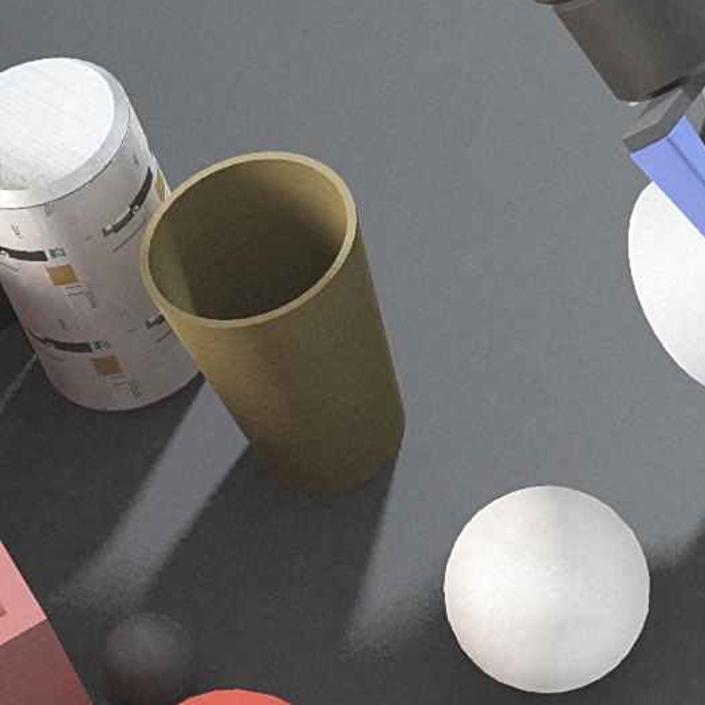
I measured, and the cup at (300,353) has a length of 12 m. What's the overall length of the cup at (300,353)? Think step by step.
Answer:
12 m can't be right, so I'll go by the picture.
Distance from the camera ~ 166.8 cm
Edges: (201, 171), (392, 455)
Size in pixels = sqrt((392 - 201)**2 + (455 - 171)**2) = 342 px
Focal length ~ 4920 px
Actual size = distance from the camera * size in pixels / focal length = 166.8 * 342 / 4920 = 11.6 cm
